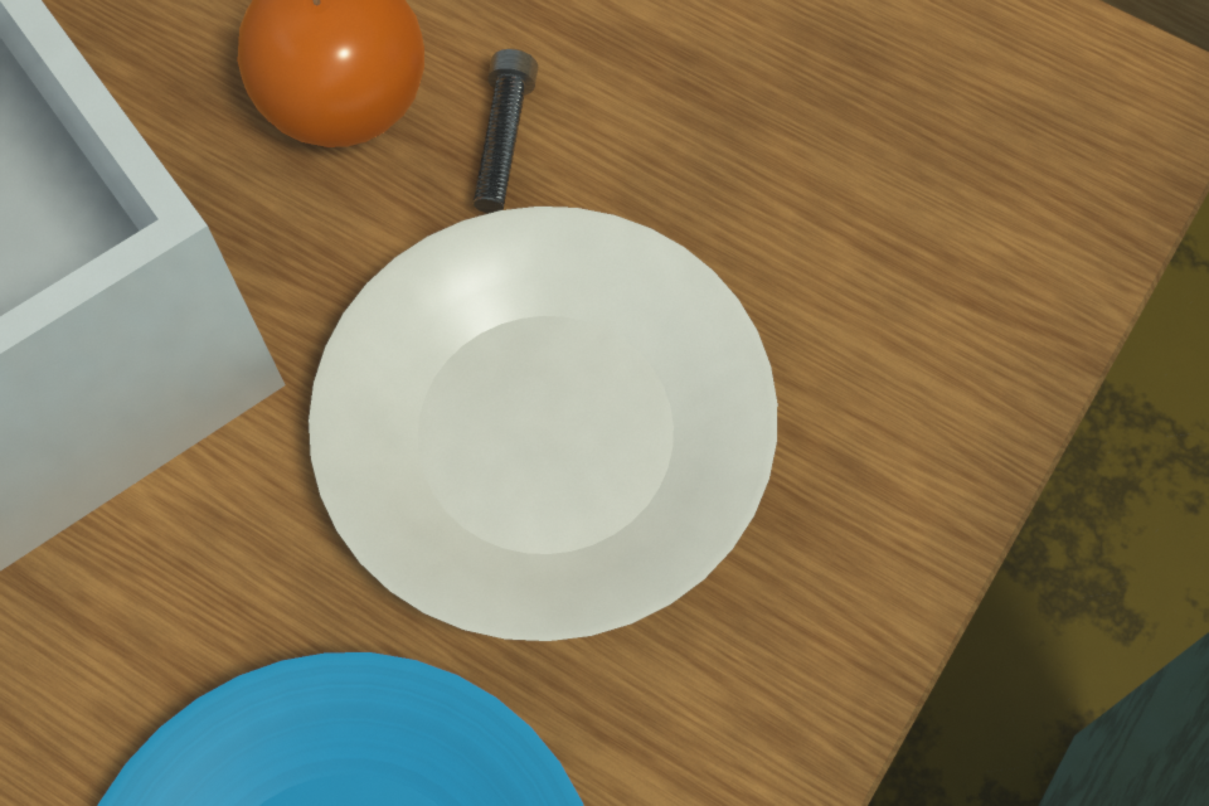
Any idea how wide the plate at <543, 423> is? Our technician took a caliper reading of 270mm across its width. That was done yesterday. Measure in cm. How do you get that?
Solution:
True size ≈ 27.0 cm (from the question)
No estimate is needed, so the answer is 27.0 cm.
